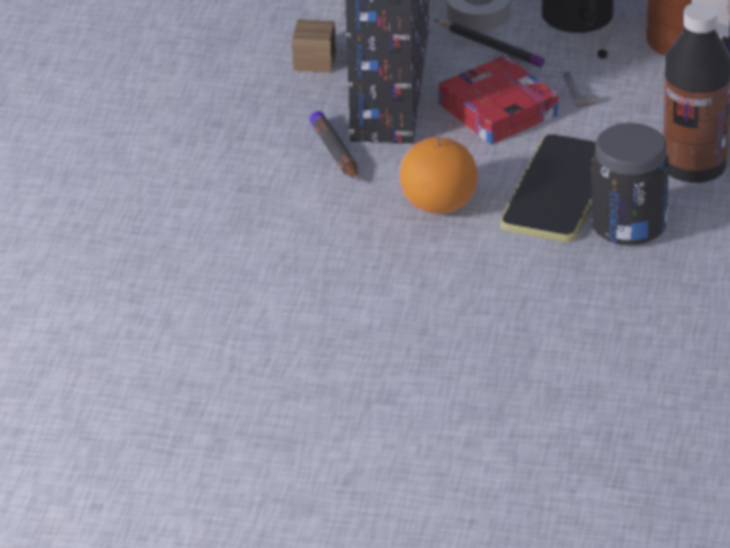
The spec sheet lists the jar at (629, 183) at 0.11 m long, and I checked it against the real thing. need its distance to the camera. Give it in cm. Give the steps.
True size ~ 11.0 cm (given)
Edges: (627, 245), (632, 124)
Size in the image = sqrt((632 - 627)**2 + (245 - 124)**2) = 121 px
Focal length ~ 3210 px
Depth = focal length * true size / size in the image = 3210 * 11.0 / 121 = 291.8 cm
